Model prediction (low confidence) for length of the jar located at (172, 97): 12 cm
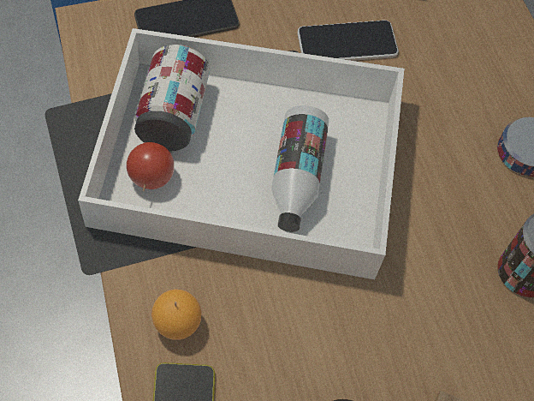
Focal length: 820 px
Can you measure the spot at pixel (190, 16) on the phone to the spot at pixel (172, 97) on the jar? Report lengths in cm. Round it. 24 cm
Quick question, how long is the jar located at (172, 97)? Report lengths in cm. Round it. 15 cm
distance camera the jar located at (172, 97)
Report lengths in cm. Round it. 115 cm
